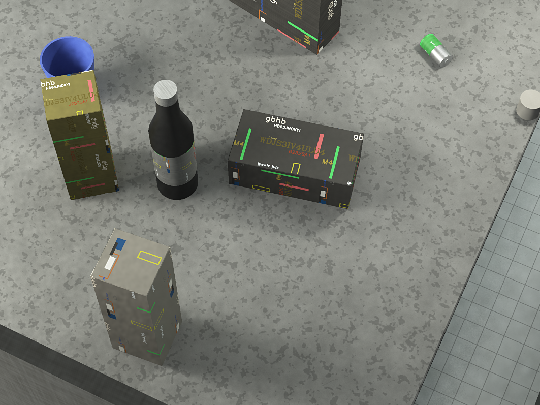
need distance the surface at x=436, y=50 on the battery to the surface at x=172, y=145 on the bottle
0.5m
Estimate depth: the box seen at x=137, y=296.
1.3m
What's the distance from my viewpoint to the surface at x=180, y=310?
1.5m
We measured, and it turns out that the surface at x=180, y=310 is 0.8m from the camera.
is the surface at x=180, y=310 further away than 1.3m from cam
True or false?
false
